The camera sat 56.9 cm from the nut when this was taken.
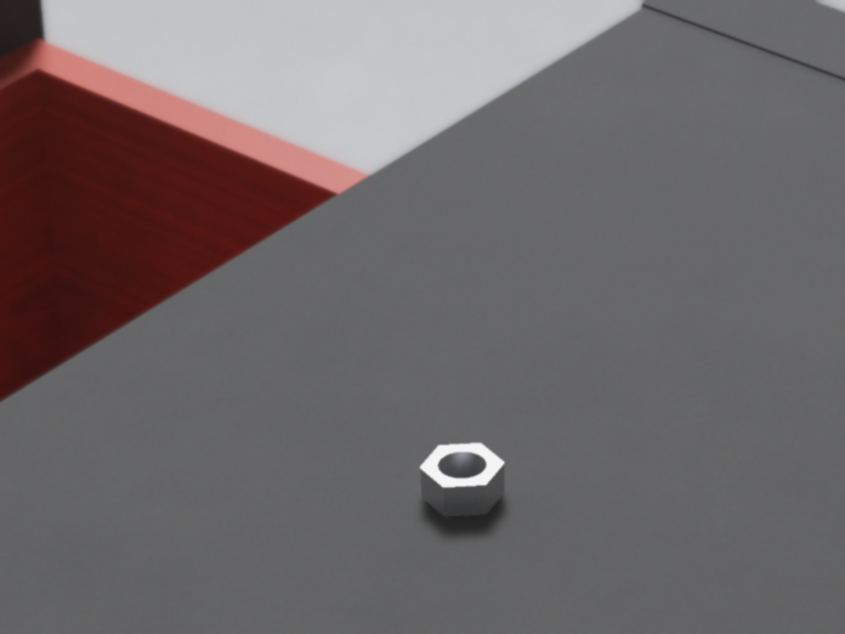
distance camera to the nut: 56.9 cm
